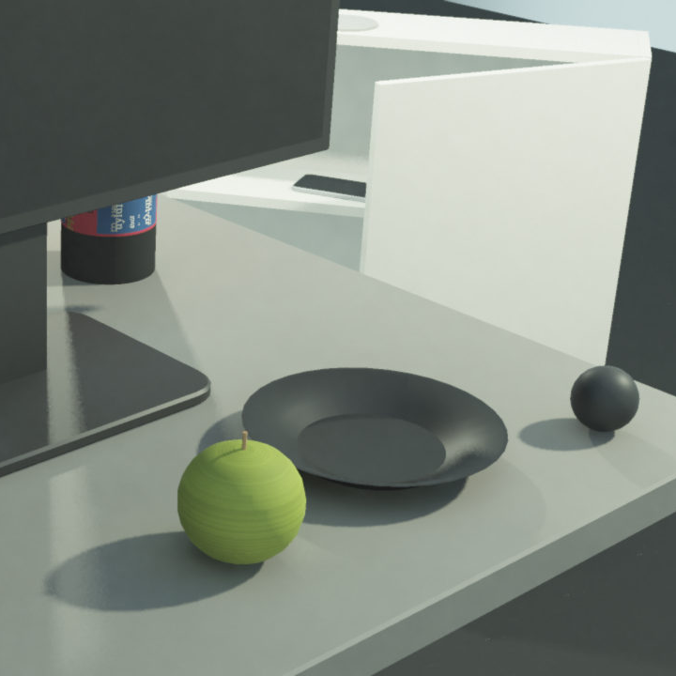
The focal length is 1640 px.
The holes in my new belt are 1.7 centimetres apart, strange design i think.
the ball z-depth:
103.5 centimetres
